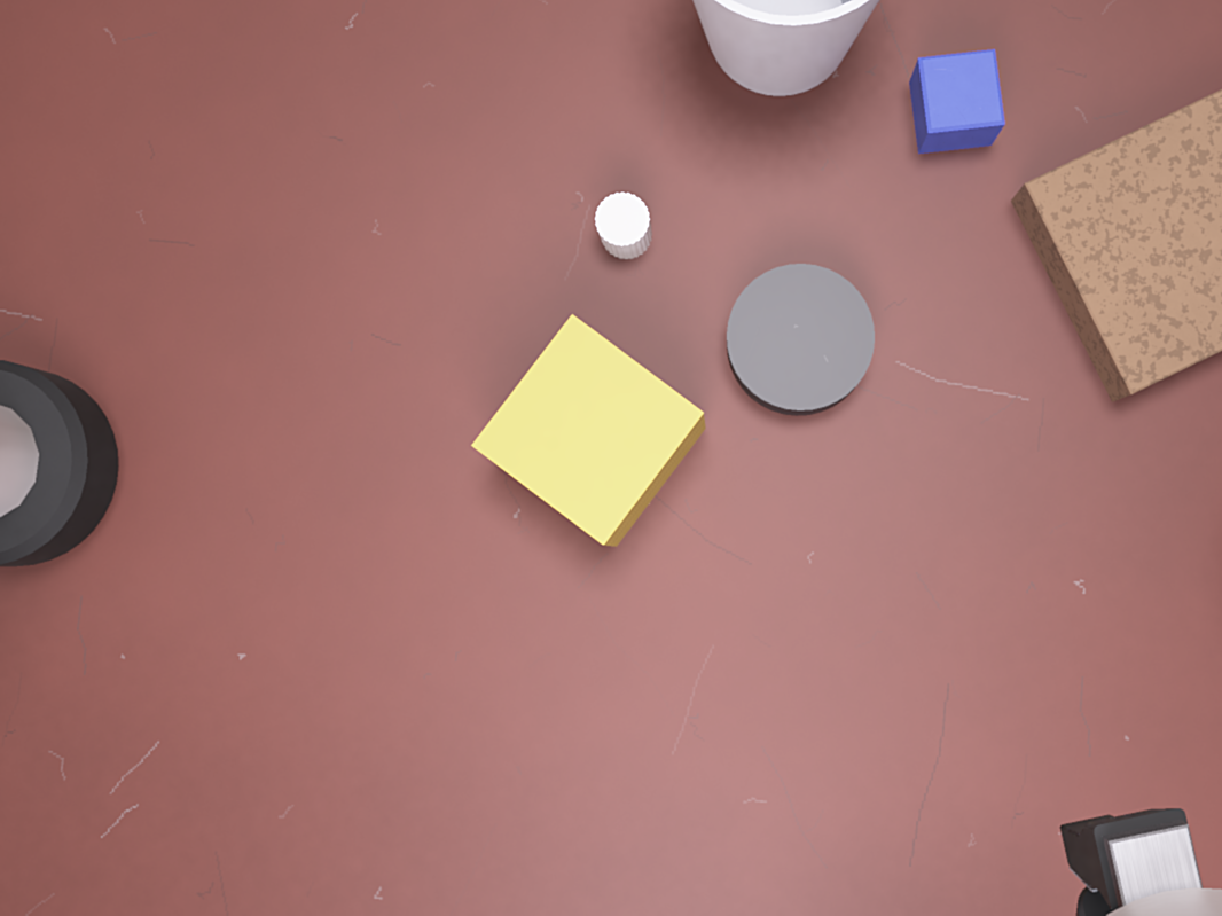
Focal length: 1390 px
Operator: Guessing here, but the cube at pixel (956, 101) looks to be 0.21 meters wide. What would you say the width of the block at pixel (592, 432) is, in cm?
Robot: 6.2 centimetres or so.
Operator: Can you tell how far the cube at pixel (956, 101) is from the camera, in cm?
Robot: That's 53.5 centimetres.
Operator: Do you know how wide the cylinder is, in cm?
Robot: It's about 5.7 centimetres across.
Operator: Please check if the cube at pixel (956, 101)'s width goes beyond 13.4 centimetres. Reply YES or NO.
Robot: NO
